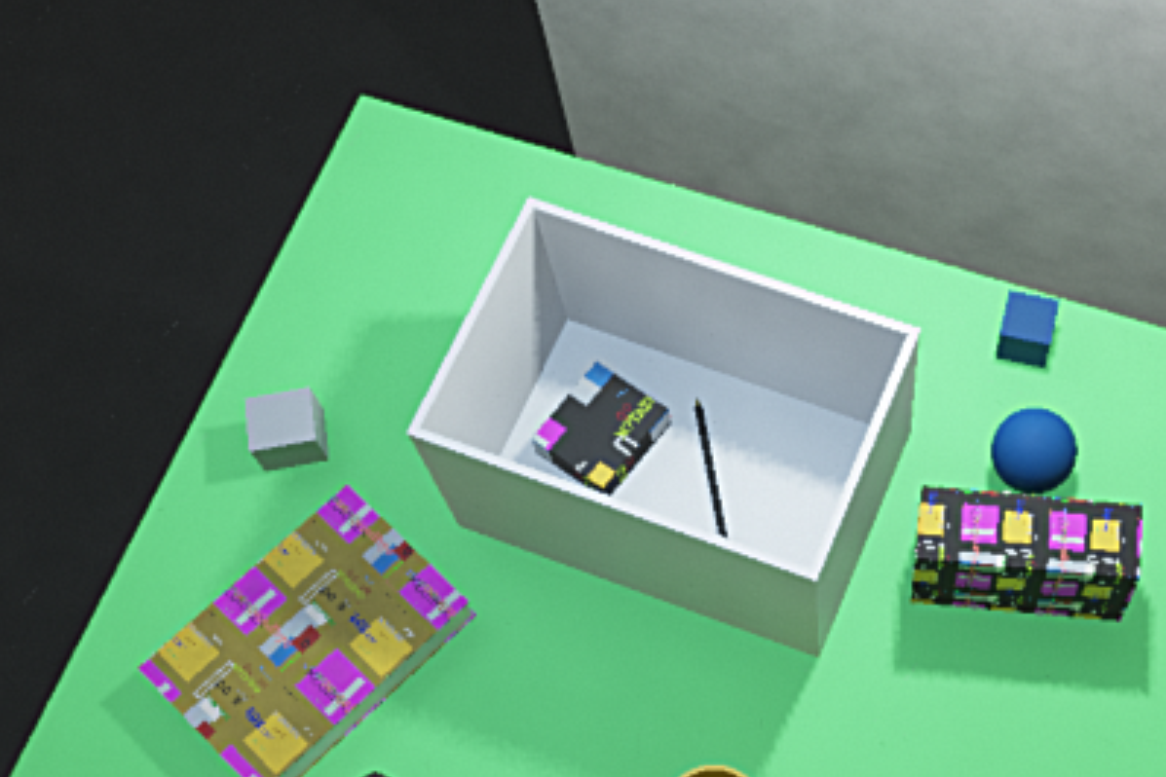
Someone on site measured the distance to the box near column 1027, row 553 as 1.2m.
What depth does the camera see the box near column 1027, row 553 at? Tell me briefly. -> Relative to the camera, the box near column 1027, row 553 sits at a depth of 1.2m.
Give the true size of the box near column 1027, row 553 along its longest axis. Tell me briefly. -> The span of the box near column 1027, row 553 along its longest direction is 0.15m.
